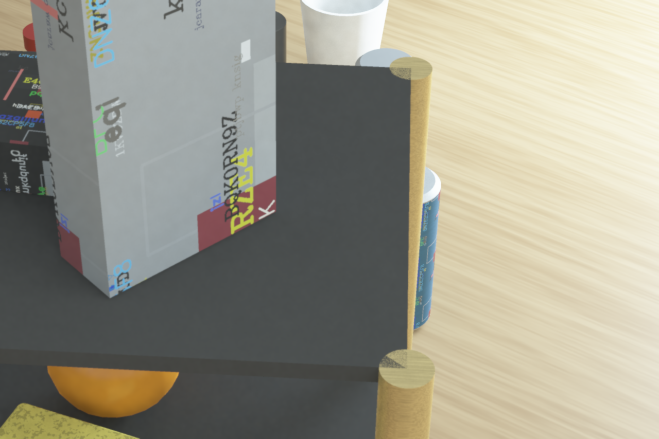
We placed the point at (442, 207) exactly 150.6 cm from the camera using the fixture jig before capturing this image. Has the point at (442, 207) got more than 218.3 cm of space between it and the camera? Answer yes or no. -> no
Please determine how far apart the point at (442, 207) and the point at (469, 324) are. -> about 17.8 cm
